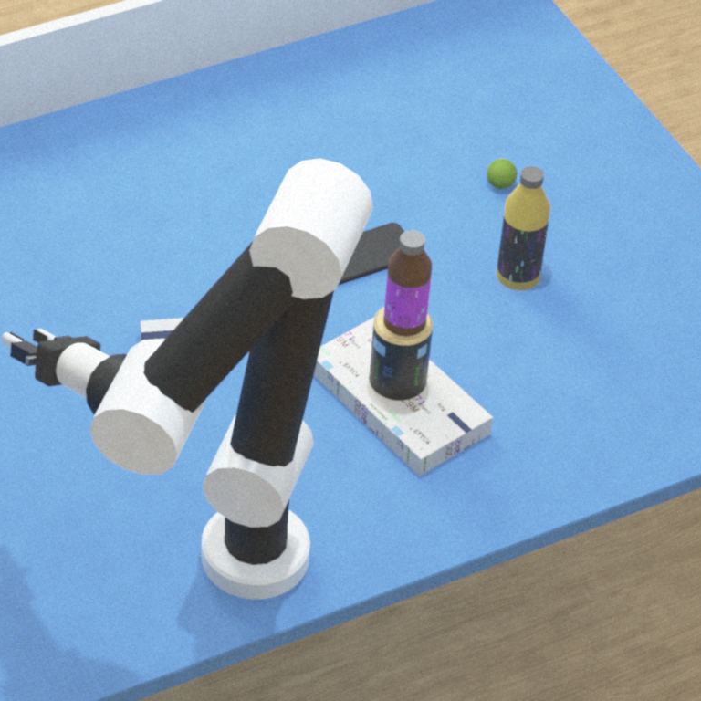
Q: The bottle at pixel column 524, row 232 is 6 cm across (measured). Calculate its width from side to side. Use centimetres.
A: 6 cm.
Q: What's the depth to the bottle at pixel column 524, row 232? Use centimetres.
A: ~320 cm.
